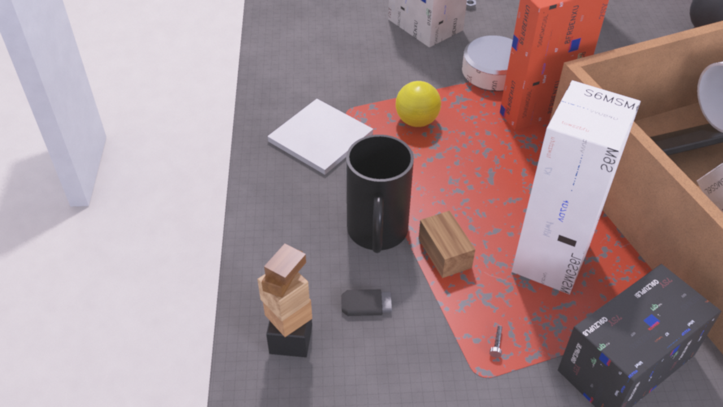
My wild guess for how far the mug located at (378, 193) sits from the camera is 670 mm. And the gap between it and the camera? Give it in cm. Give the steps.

Physical size ≈ 12.4 cm
Edges: (380, 134), (380, 251)
Size in the image = 251 − 134 = 117 px
Focal length ≈ 770 px
Distance = focal length × physical size / size in the image = 770 × 12.4 / 117 = 81.6 cm
